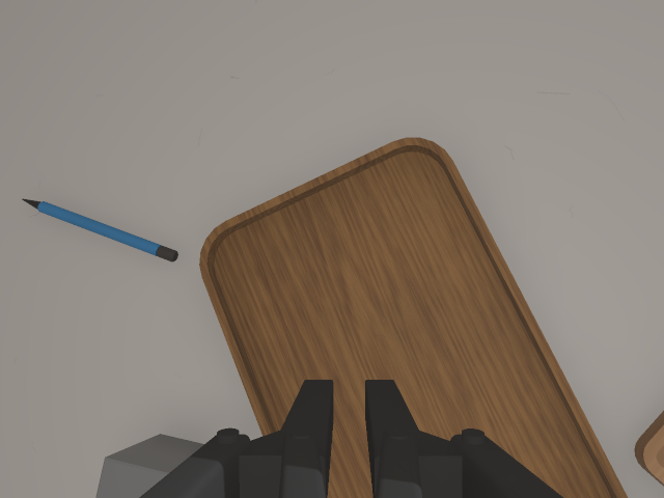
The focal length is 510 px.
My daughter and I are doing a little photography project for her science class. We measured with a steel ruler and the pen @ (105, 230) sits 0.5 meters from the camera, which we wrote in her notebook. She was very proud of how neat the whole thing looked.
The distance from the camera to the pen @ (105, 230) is 0.5 meters.
